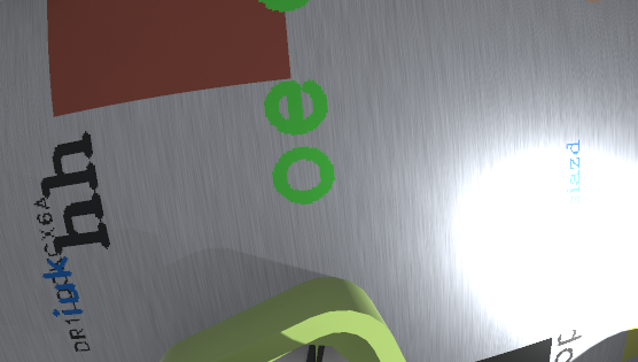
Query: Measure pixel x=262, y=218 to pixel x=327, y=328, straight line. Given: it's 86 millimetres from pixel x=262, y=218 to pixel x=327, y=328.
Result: 86 millimetres
